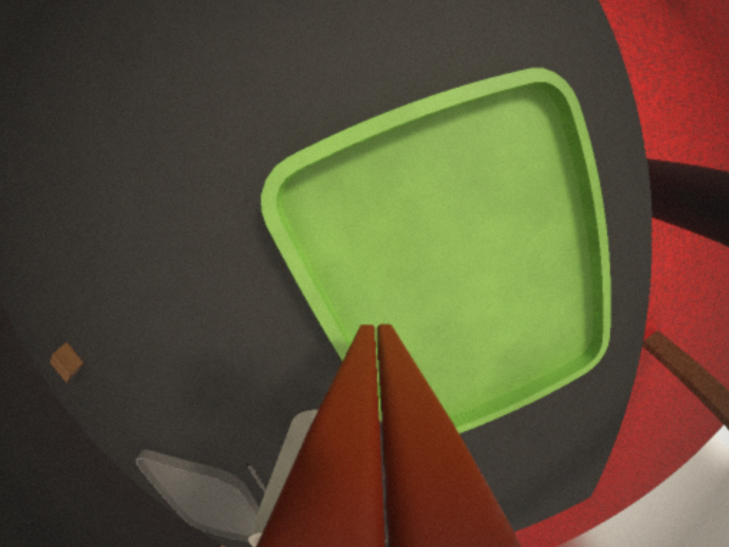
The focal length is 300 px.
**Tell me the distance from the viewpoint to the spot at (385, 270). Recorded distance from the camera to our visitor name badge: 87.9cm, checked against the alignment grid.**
approximately 17cm

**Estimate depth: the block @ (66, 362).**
approximately 18.6cm

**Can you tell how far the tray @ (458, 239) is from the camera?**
approximately 16.4cm

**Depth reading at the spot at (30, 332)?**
approximately 19.6cm

